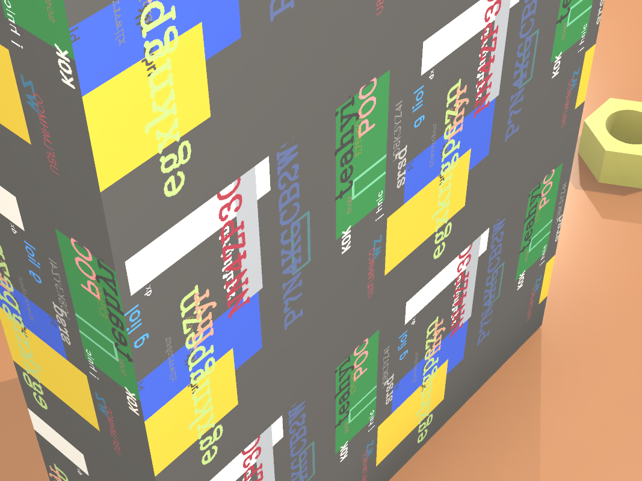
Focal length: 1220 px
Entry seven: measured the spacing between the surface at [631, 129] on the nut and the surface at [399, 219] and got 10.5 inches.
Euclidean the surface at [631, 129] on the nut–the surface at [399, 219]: 10.5 inches
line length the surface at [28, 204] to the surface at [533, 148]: 7.6 inches
